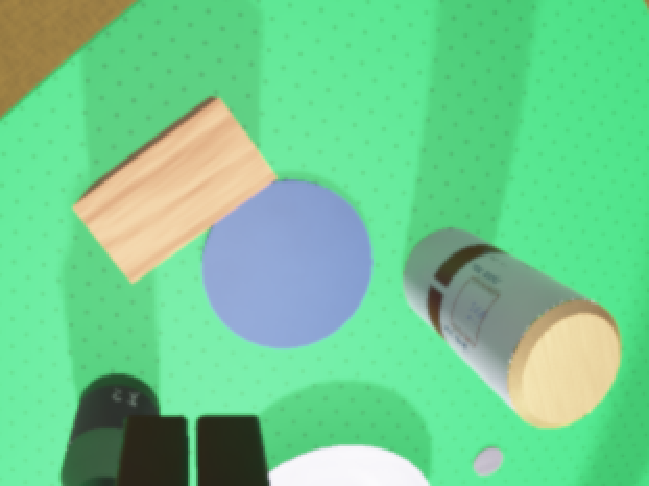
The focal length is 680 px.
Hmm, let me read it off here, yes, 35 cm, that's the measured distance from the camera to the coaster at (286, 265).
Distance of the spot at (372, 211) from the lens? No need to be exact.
36 cm
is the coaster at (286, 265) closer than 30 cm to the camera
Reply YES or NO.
NO
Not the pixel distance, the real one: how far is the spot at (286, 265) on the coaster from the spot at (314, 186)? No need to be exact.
4 cm
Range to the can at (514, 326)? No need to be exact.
25 cm
